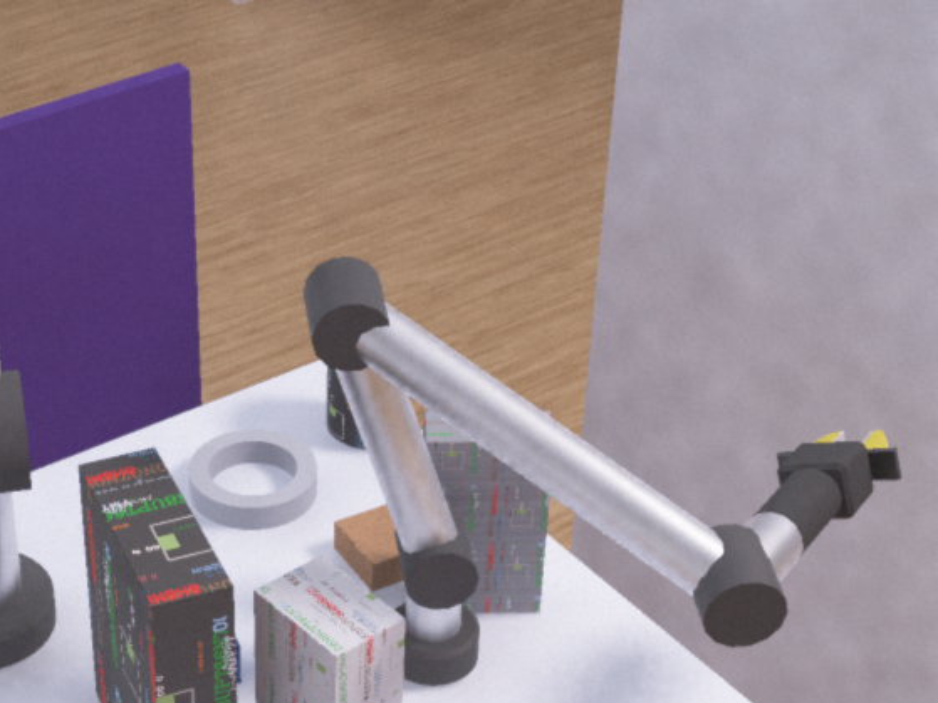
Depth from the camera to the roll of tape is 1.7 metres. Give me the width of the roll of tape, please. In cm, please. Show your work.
Depth = 170.0 cm (your figure)
Endpoints: (190, 479), (316, 479)
Size in the image = 316 - 190 = 126 px
Focal length ~ 2220 px
Physical size = depth * size in the image / focal length = 170.0 * 126 / 2220 = 9.6 cm
